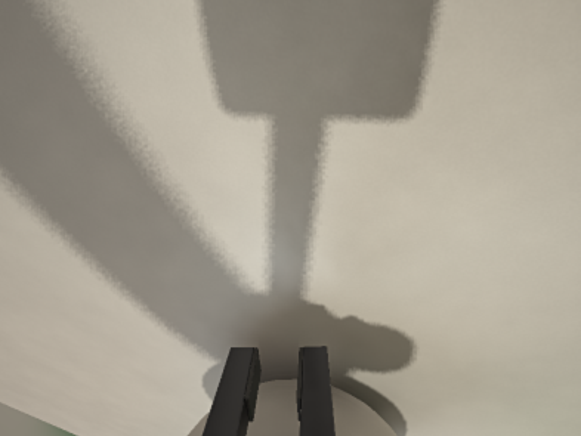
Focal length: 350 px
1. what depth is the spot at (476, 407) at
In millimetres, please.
168 millimeters.
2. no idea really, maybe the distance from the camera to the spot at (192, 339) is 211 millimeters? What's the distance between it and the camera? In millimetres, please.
200 millimeters.
